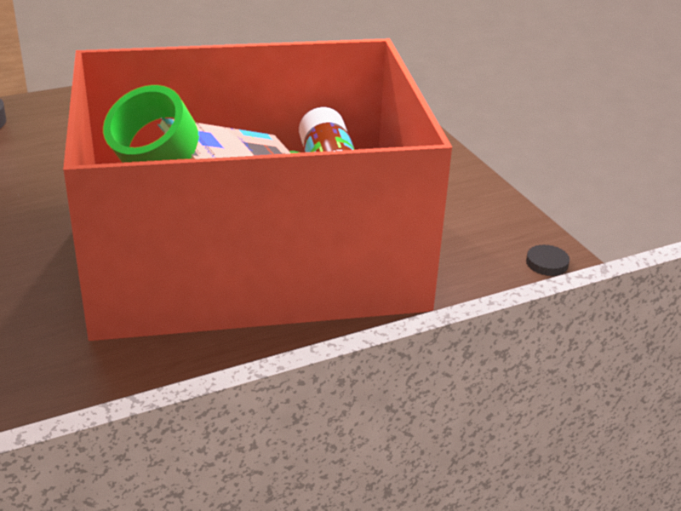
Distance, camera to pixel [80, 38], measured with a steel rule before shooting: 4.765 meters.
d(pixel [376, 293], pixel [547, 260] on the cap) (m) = 0.286
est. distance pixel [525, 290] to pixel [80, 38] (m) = 4.223
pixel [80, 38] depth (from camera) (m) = 4.765
